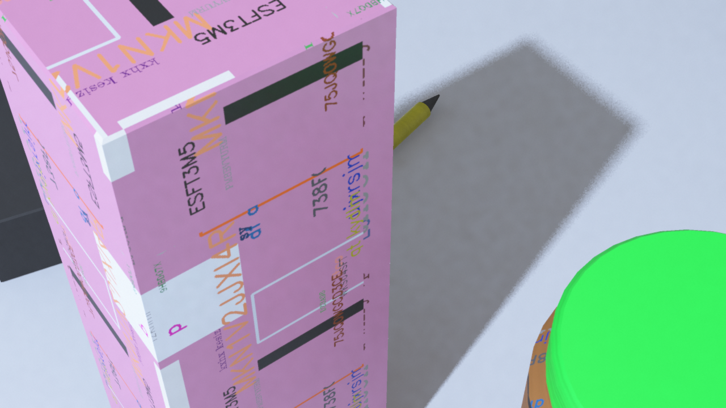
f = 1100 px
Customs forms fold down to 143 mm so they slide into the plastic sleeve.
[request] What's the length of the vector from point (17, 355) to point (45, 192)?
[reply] About 156 mm.
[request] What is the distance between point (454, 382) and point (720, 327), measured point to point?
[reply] Estimated: 179 mm.
